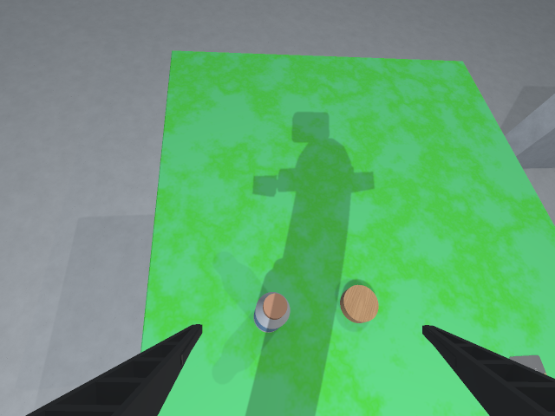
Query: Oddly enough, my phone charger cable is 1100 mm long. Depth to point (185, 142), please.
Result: The camera is 594 mm from point (185, 142).
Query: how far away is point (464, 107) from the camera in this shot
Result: It's roughly 734 mm from the lens.
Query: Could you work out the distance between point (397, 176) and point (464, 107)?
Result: They're about 312 mm apart.
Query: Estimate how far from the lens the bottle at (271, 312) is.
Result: The depth is 358 mm.
